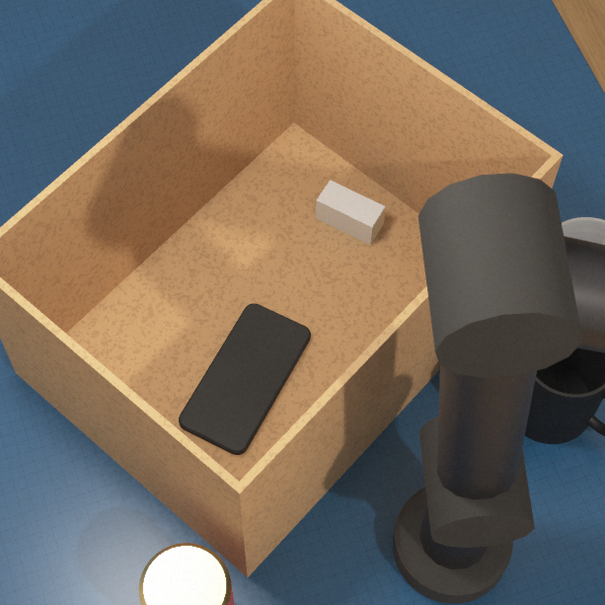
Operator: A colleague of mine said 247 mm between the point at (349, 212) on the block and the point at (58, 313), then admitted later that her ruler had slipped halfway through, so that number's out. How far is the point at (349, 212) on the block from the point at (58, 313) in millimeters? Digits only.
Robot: 299
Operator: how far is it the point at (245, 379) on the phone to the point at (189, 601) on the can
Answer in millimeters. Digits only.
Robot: 261
